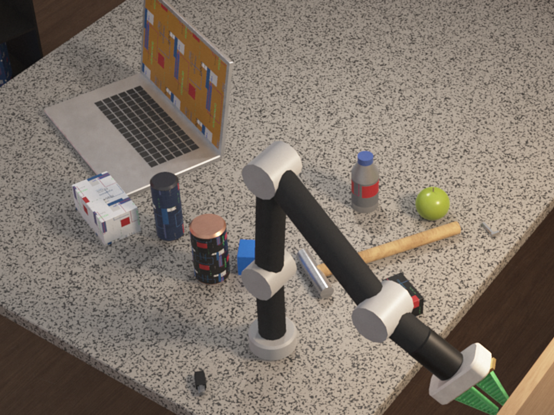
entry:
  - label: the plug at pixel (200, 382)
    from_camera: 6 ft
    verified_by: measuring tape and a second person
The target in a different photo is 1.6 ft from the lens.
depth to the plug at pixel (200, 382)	6 ft.
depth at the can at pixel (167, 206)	7 ft.
